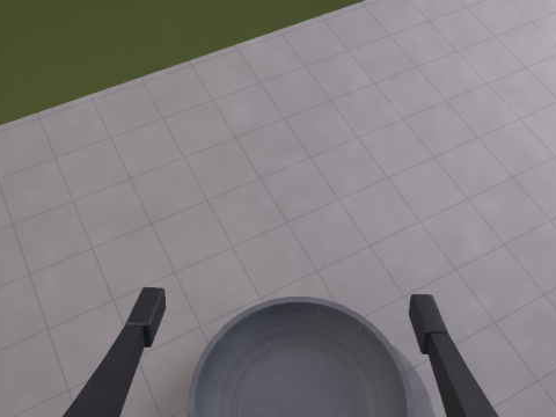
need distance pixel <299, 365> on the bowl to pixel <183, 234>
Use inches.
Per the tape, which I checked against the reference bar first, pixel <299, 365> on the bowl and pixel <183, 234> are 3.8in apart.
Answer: 3.8
